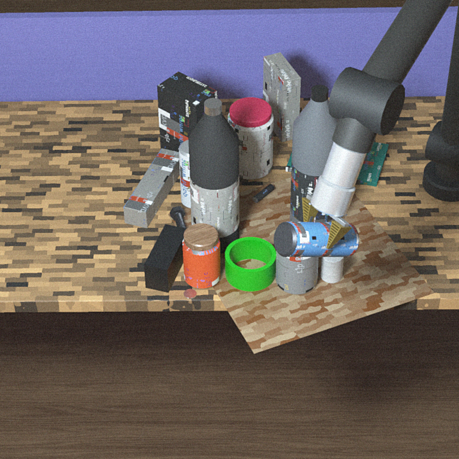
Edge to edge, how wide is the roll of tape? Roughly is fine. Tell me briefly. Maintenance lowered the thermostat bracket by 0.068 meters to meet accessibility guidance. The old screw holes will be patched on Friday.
Around 0.1 meters across.

